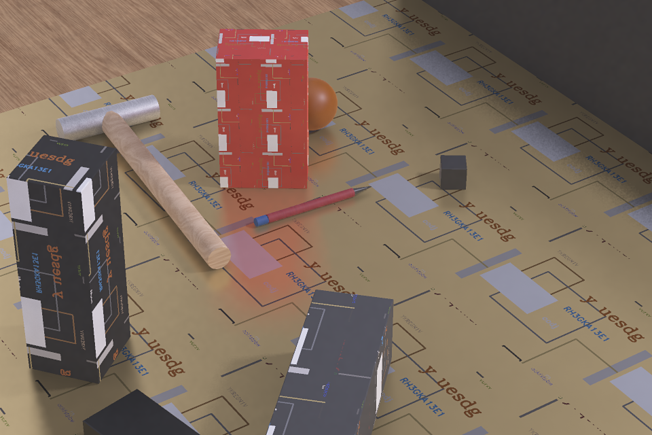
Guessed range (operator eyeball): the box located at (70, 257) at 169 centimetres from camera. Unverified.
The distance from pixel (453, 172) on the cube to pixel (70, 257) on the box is 47 centimetres.
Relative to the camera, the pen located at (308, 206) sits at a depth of 175 centimetres.
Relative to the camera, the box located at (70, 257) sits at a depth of 146 centimetres.
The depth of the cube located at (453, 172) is 178 centimetres.
